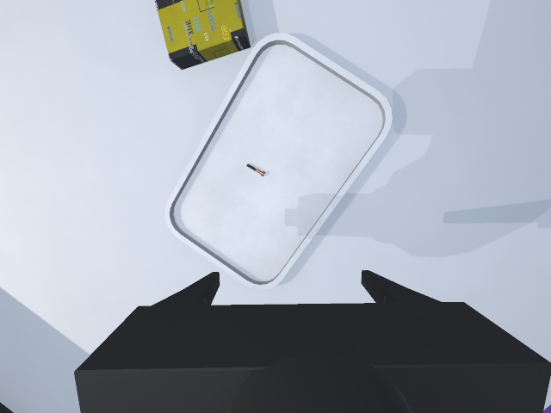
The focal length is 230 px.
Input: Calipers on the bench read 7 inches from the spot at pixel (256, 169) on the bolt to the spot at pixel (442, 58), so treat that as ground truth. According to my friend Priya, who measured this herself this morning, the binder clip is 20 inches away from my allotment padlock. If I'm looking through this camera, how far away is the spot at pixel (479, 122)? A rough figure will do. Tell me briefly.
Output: 8 inches.
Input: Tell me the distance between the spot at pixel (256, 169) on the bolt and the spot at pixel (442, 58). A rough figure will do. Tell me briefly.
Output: According to the information above, 7 inches.
